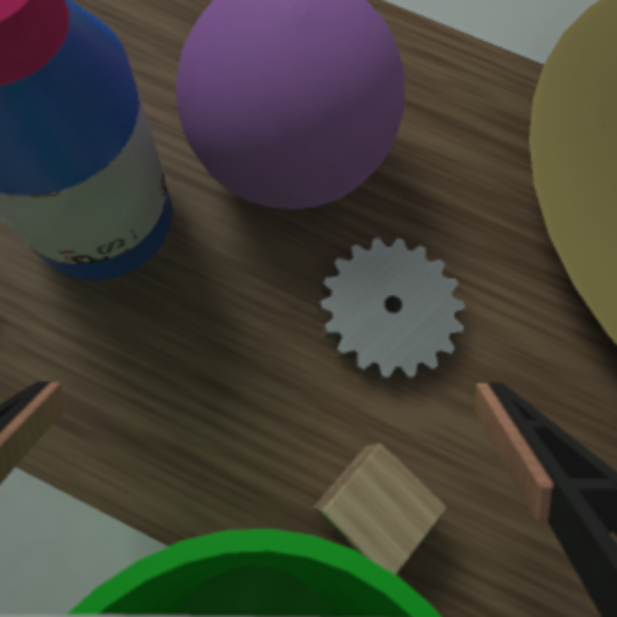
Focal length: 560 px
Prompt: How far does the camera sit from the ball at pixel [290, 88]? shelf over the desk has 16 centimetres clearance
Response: 13 centimetres

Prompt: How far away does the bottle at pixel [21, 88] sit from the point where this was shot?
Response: 10 centimetres

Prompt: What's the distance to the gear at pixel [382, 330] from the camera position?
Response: 17 centimetres

